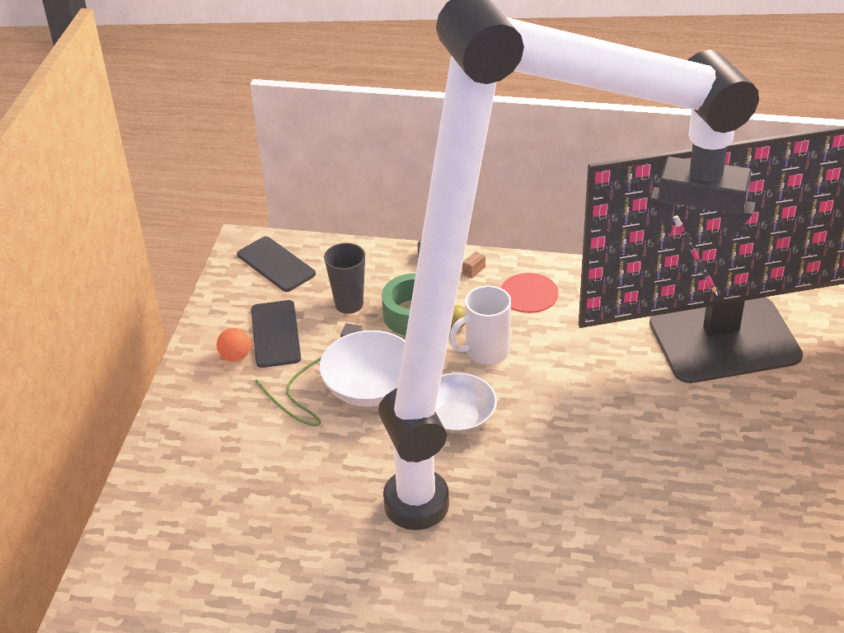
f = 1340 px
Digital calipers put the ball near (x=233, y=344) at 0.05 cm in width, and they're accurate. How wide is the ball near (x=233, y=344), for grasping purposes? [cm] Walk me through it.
0.05 cm can't be right, so I'll go by the picture.
Depth ≈ 221.9 cm
Endpoints: (217, 344), (250, 344)
Apparent size = 250 − 217 = 33 px
True size = depth × apparent size ÷ focal length = 221.9 × 33 ÷ 1340 = 5.5 cm
